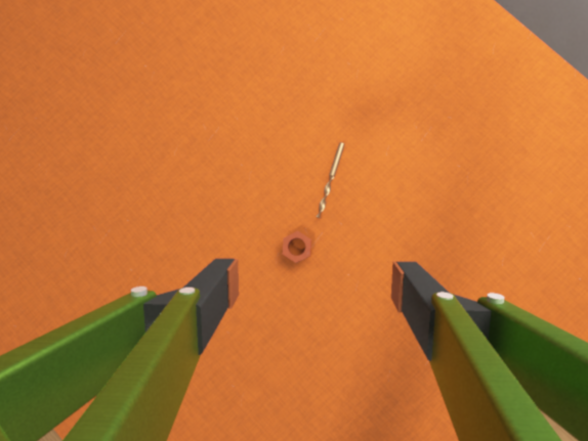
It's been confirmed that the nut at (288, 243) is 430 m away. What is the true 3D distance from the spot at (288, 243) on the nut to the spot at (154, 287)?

Around 172 mm.

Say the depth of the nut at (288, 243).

About 430 mm, going by the photo. Is 430 m a typo?

